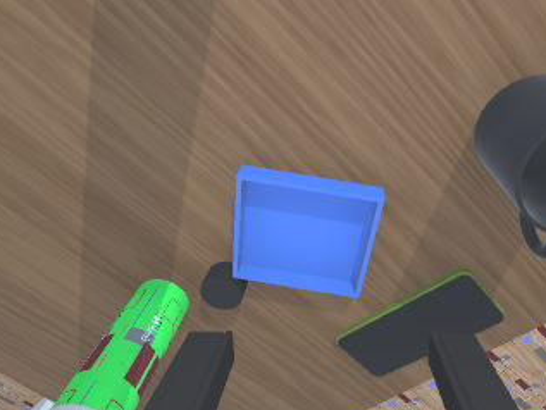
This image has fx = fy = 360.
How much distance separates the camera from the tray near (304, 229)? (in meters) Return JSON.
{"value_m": 0.324}
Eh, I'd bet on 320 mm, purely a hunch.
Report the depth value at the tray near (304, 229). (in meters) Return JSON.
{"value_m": 0.324}
